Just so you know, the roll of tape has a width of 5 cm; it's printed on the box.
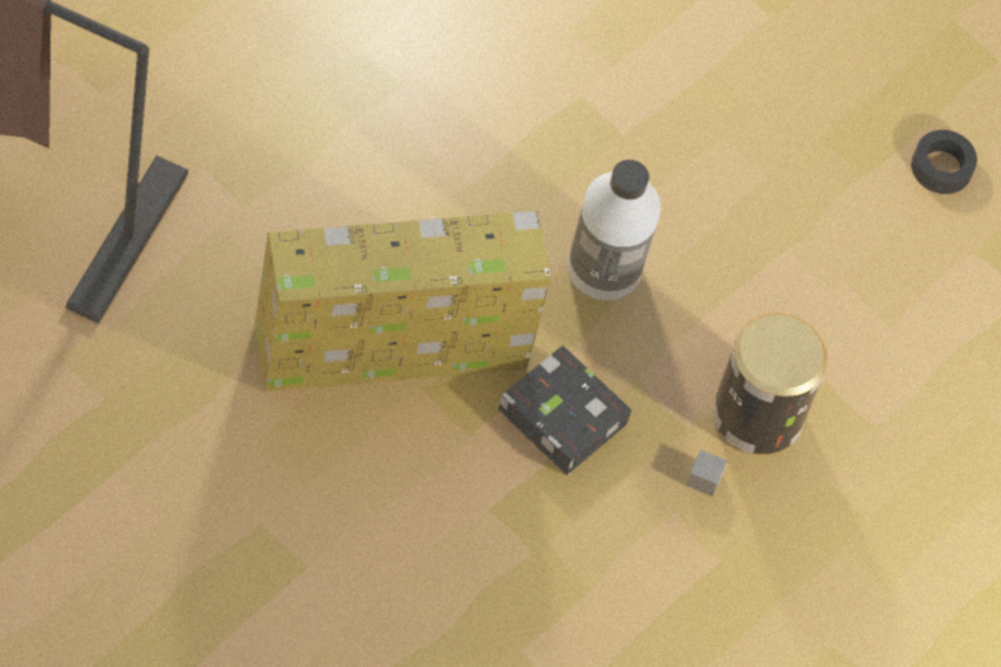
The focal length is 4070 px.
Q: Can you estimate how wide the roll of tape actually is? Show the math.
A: Actual size = 5.0 cm (as stated)
Answer: 5.0 cm
